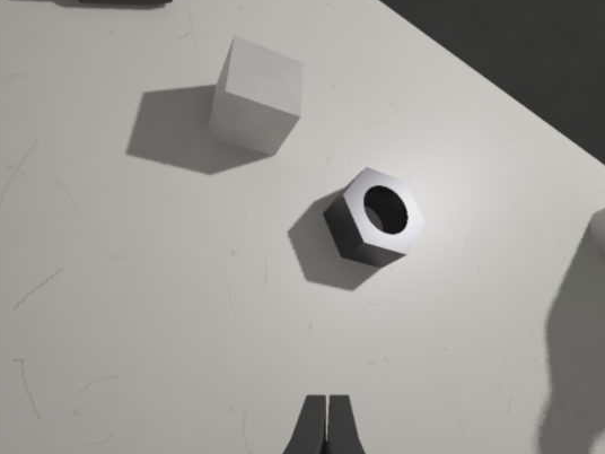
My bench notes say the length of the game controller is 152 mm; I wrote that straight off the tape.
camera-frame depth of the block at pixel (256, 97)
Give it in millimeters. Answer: around 156 mm
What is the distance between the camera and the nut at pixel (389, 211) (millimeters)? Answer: around 192 mm
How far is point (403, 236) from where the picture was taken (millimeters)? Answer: around 174 mm
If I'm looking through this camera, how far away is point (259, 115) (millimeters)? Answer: around 163 mm
